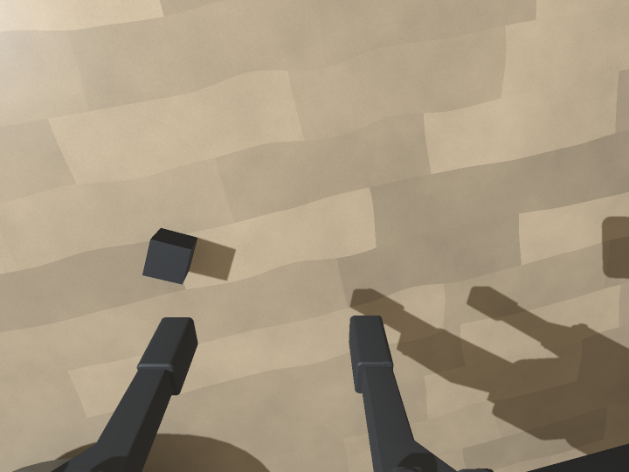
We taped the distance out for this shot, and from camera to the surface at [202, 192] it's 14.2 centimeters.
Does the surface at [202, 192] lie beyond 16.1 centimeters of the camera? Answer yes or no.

no

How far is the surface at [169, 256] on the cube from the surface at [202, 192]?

2.7 centimeters

